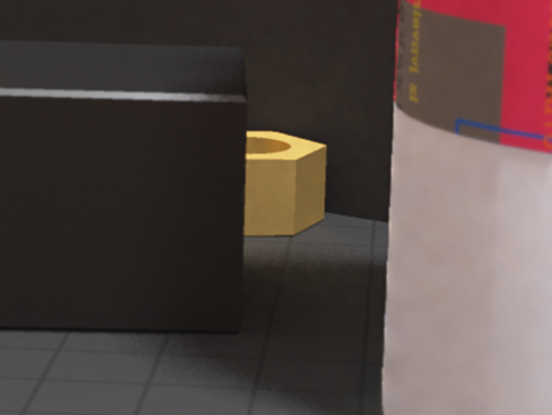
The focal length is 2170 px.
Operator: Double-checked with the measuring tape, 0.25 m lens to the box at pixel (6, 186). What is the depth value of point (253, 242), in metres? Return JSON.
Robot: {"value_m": 0.302}
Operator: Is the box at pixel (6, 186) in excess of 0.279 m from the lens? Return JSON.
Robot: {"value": false}
